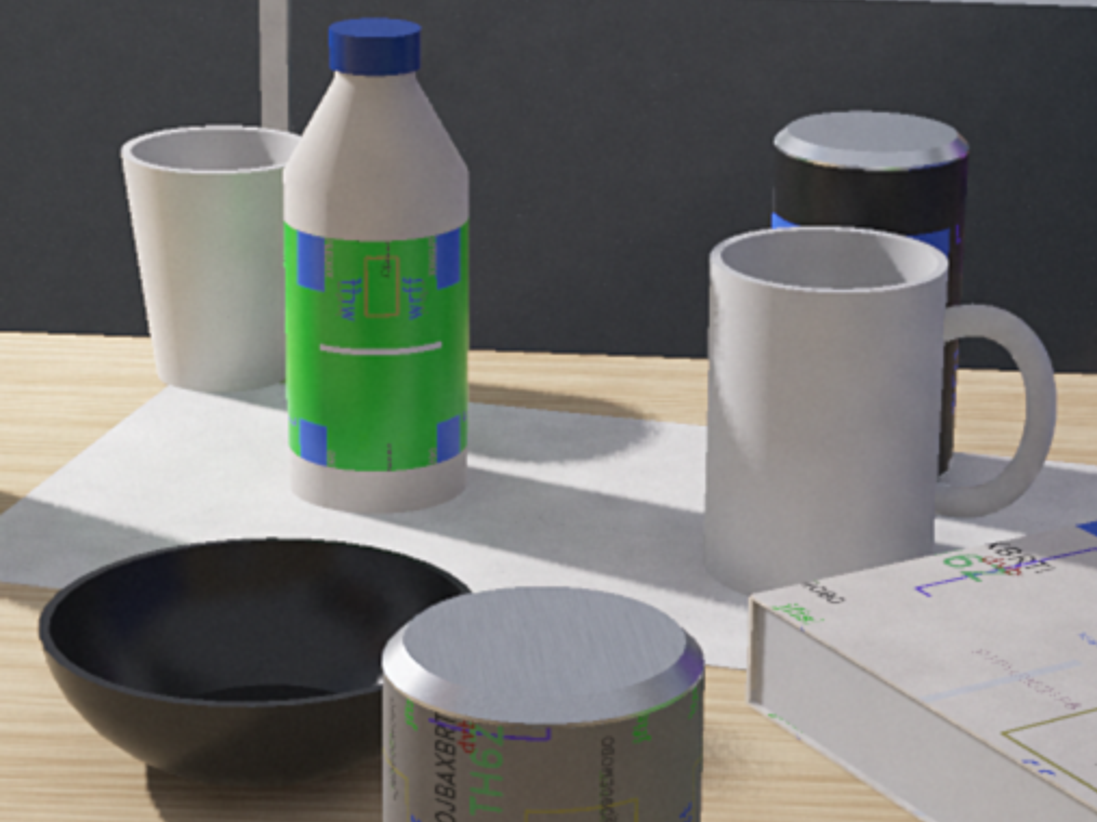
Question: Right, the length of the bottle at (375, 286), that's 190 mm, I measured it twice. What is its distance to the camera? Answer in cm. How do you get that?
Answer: True size = 19.0 cm (given)
Endpoints: (375, 20), (375, 513)
Size in the image = 513 - 20 = 493 px
Focal length ≈ 3140 px
Distance = focal length * true size / size in the image = 3140 * 19.0 / 493 = 121.0 cm
